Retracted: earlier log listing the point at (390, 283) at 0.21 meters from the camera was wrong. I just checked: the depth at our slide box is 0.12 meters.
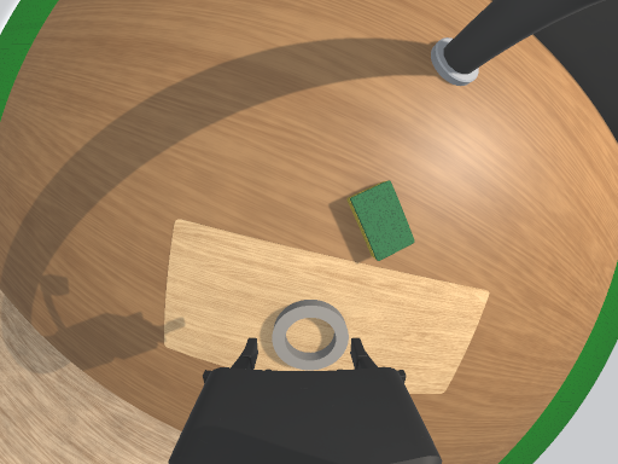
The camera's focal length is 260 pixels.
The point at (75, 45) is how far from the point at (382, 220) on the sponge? 0.733 meters
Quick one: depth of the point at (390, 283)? 0.386 meters
